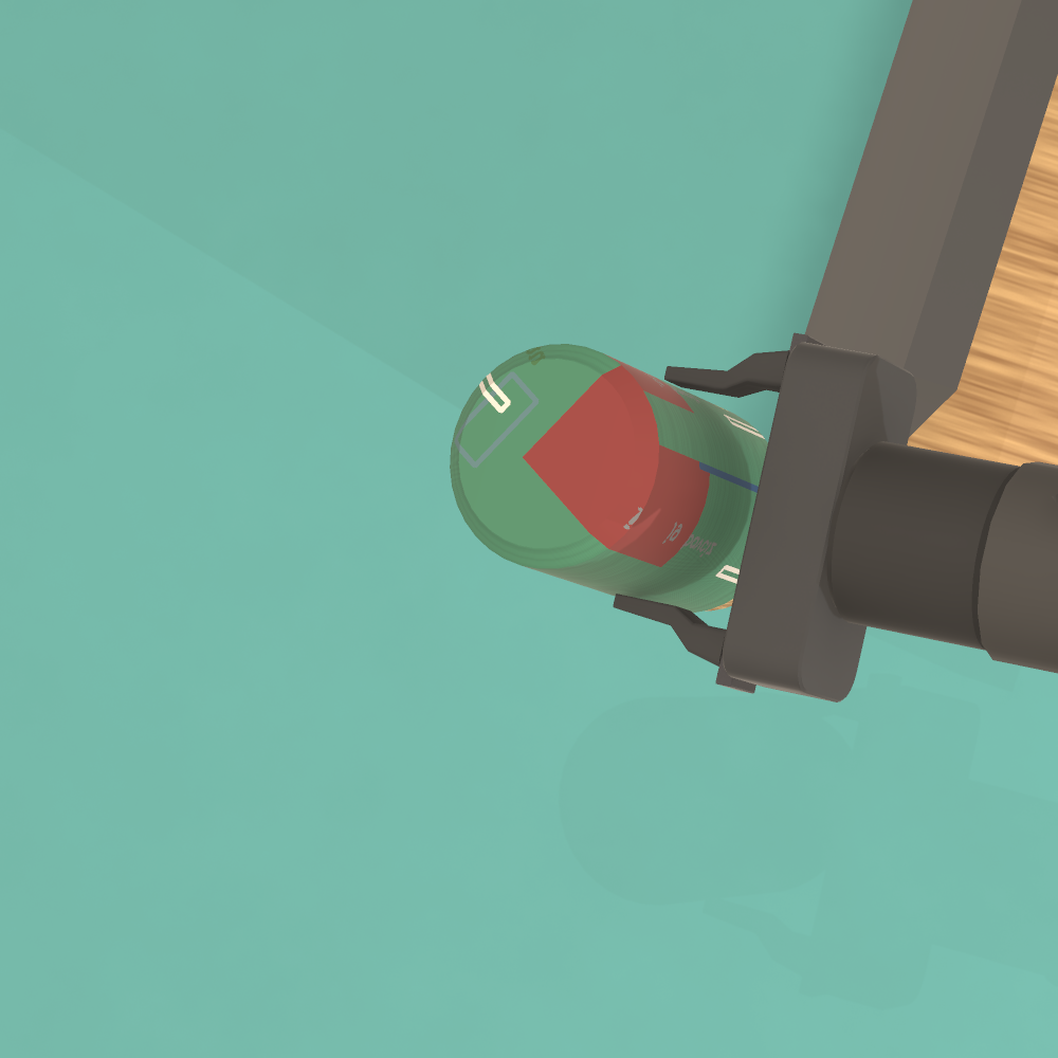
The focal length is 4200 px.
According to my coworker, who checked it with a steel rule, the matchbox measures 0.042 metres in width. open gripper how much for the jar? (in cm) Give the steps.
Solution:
Depth ≈ 136.9 cm
Edges: (572, 581), (640, 372)
Span in pixels = √((640 − 572)² + (581 − 372)²) = 220 px
Real span = depth × span in pixels / focal length = 136.9 × 220 / 4200 = 7.2 cm
